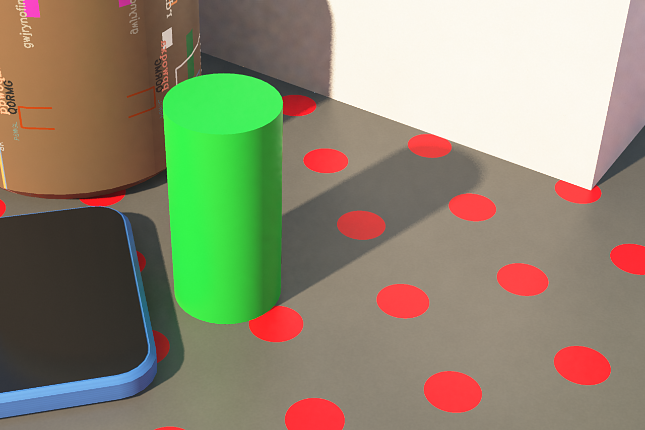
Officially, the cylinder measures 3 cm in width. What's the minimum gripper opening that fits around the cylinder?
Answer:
The physical width of the cylinder comes out to 3 cm.
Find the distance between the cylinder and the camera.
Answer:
Measured from the camera, the cylinder is 29 cm away.
